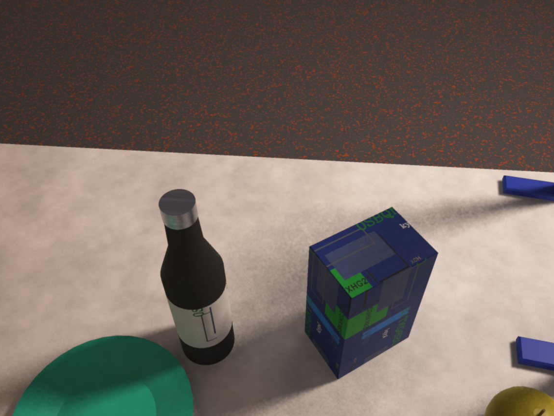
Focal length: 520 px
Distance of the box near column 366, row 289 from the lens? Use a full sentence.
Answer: Along the camera's viewing axis, the box near column 366, row 289 is 44.8 centimetres out.
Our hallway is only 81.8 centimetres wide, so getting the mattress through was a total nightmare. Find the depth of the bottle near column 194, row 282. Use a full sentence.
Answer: The range from the camera to the bottle near column 194, row 282 is 46.5 centimetres.
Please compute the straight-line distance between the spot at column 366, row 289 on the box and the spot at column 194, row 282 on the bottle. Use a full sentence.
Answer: Measured in 3D, the distance from the spot at column 366, row 289 on the box to the spot at column 194, row 282 on the bottle is 15.2 centimetres.
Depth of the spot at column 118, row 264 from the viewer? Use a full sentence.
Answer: The range from the camera to the spot at column 118, row 264 is 66.8 centimetres.
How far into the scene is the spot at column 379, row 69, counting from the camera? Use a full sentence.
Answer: Along the camera's viewing axis, the spot at column 379, row 69 is 206.7 centimetres out.
